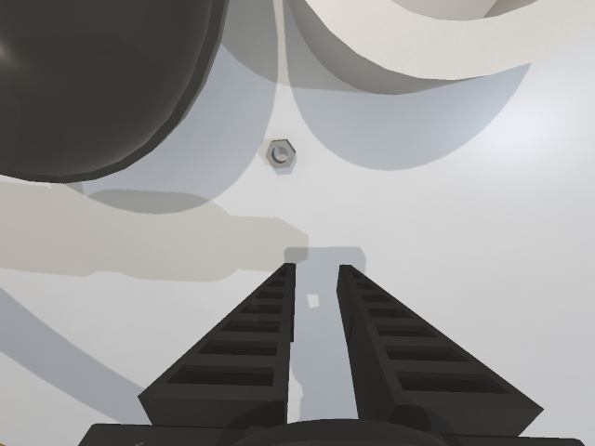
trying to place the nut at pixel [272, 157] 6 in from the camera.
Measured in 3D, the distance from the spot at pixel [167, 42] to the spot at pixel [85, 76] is 2 in.
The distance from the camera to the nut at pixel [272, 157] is 4 in.
